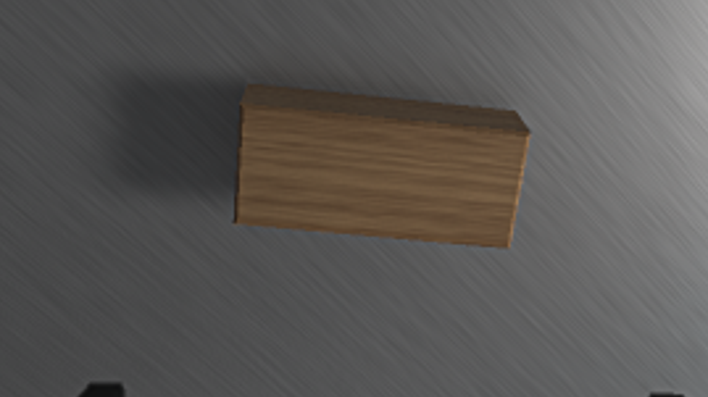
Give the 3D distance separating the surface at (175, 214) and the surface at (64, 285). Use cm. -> 4.4
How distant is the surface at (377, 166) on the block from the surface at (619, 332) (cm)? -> 11.1
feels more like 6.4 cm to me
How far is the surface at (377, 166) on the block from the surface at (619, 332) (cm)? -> 11.1
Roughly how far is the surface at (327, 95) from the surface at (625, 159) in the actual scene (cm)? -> 9.5
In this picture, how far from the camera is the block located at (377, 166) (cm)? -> 26.4
